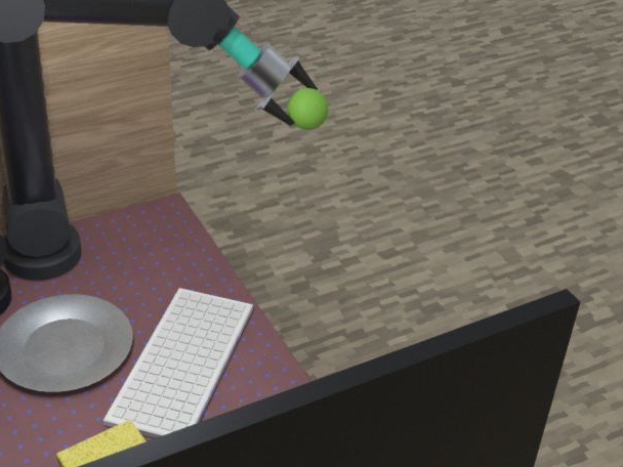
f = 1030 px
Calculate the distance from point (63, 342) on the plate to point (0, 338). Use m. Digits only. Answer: 0.1
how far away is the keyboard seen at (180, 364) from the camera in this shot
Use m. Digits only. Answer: 1.58
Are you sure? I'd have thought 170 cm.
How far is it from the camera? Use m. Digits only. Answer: 1.58
